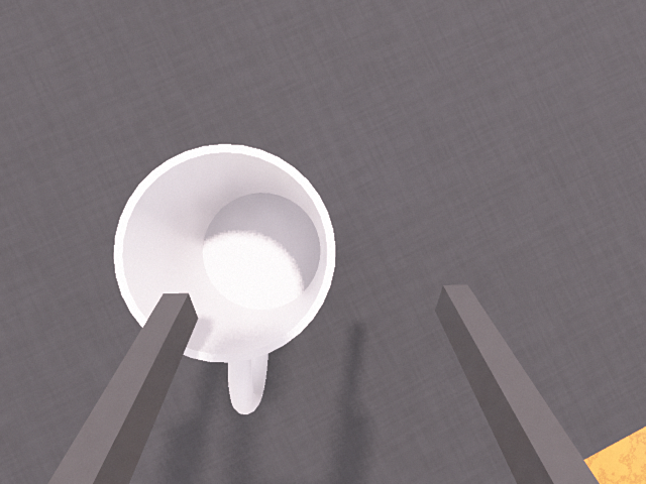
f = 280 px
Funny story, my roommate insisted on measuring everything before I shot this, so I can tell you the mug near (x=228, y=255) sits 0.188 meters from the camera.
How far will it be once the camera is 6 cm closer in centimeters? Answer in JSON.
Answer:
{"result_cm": 12.8}
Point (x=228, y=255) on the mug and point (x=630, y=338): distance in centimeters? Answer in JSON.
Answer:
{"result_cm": 29.1}
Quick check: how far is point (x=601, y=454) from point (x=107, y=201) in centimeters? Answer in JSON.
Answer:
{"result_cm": 158.6}
